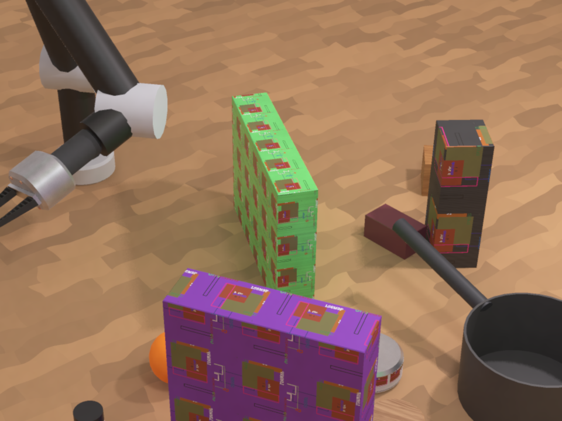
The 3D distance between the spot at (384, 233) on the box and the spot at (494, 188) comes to 25.8 cm.
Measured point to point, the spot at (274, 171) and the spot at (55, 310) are 35.8 cm apart.
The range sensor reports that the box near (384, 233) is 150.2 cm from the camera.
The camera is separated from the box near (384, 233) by 150.2 cm.
